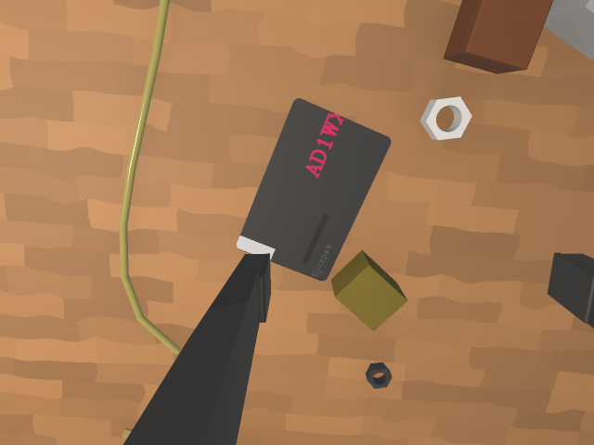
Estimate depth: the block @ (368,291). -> The range from the camera to the block @ (368,291) is 210 mm.
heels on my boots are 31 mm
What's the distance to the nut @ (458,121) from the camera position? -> The depth of the nut @ (458,121) is 204 mm.
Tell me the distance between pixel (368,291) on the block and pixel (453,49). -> Going straight from pixel (368,291) on the block to pixel (453,49) covers 121 mm.
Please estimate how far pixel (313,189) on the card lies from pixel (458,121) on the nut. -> The direct distance between pixel (313,189) on the card and pixel (458,121) on the nut works out to 79 mm.
